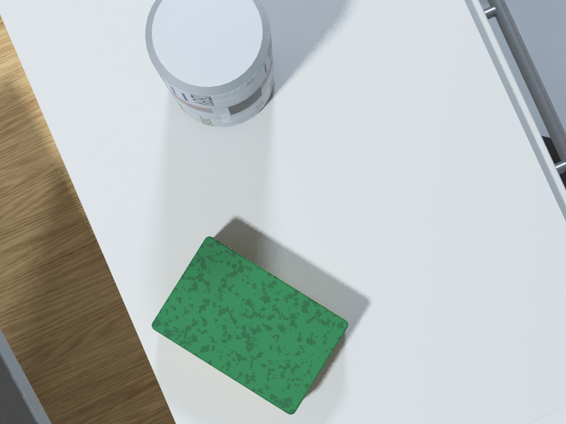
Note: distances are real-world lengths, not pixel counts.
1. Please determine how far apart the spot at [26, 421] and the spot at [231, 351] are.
26 cm
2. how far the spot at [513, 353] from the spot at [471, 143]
13 cm
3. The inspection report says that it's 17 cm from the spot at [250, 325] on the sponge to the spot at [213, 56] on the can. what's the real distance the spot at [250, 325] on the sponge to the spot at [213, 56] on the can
17 cm
